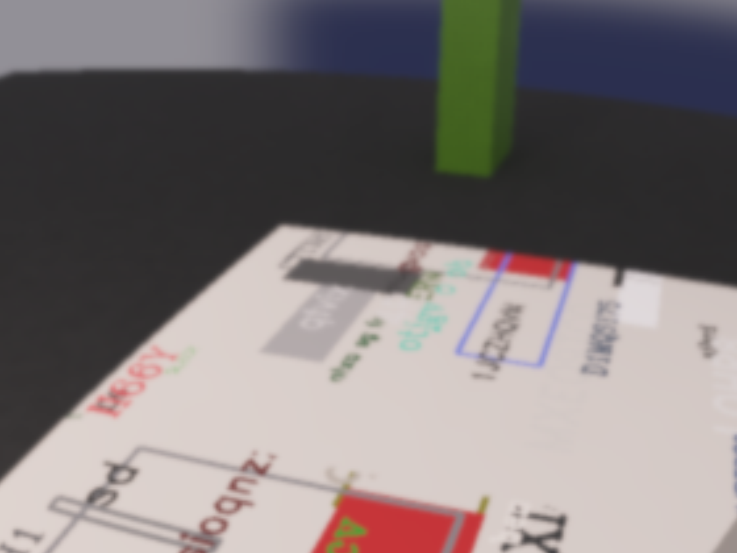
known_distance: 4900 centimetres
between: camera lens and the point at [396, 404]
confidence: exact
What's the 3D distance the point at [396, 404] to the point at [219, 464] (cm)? Close to 7 centimetres.
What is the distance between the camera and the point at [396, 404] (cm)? I think there's been a mix-up: it looks like 29 centimetres, not 4900 centimetres.
